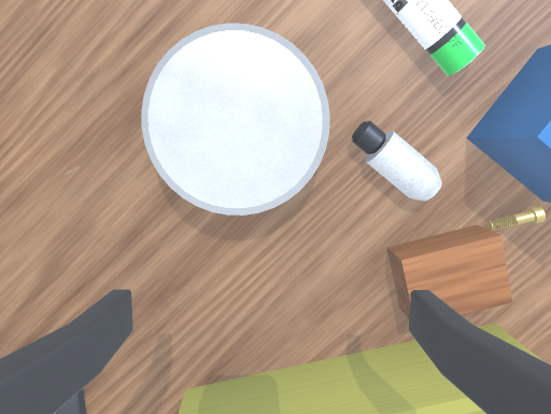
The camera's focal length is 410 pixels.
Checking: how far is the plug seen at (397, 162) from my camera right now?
Roughly 20.1 centimeters.
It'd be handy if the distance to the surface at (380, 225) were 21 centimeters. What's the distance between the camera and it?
Roughly 22.7 centimeters.
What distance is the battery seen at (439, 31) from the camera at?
Roughly 19.3 centimeters.
